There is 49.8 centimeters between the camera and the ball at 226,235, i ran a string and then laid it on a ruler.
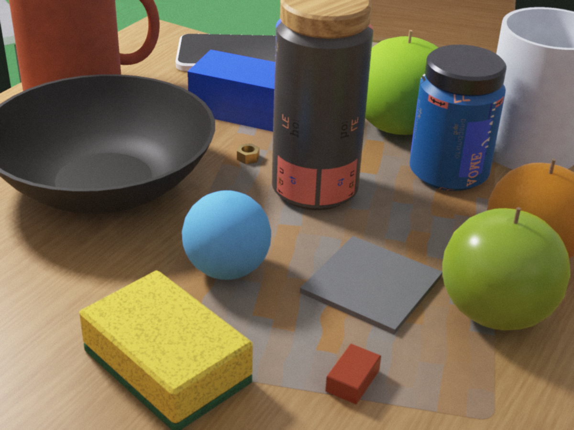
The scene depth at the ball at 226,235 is 49.8 centimeters.
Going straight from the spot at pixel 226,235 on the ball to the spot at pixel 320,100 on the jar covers 10.6 centimeters.
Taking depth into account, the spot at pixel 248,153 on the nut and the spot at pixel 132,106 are 9.3 centimeters apart.
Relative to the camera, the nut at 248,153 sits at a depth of 63.5 centimeters.
